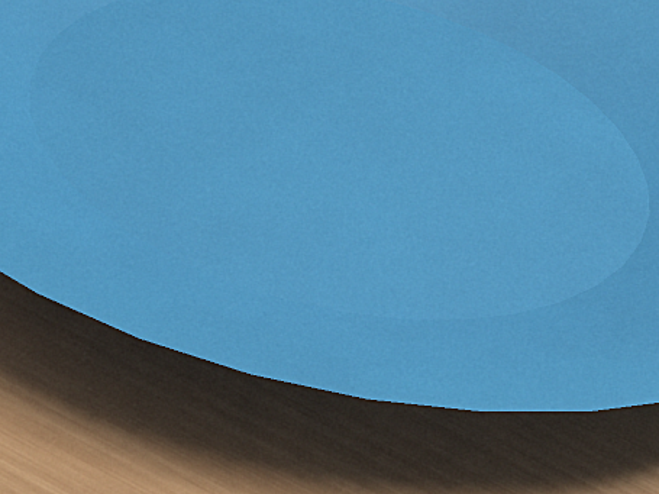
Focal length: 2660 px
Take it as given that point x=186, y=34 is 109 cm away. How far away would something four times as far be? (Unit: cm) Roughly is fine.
436

